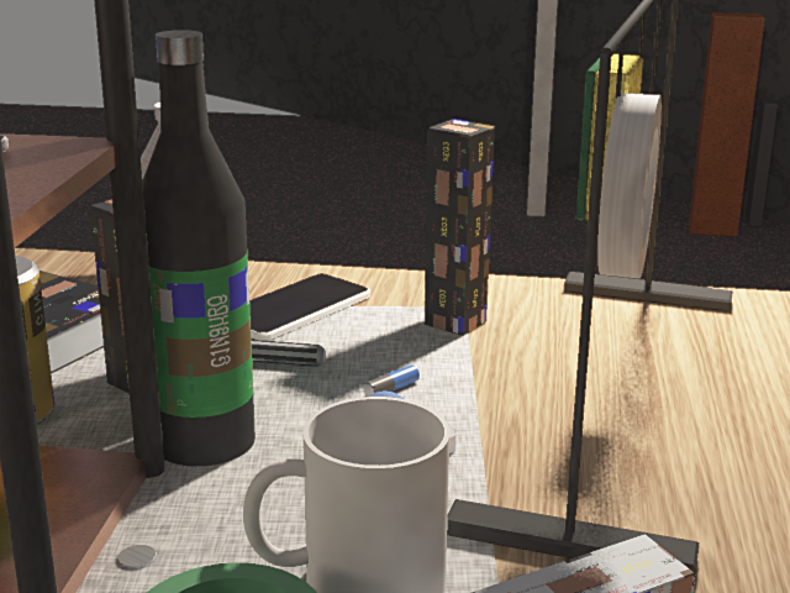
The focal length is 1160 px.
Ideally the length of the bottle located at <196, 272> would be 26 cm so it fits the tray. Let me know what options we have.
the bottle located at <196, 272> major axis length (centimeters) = 30
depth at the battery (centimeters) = 94
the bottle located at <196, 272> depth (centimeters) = 78
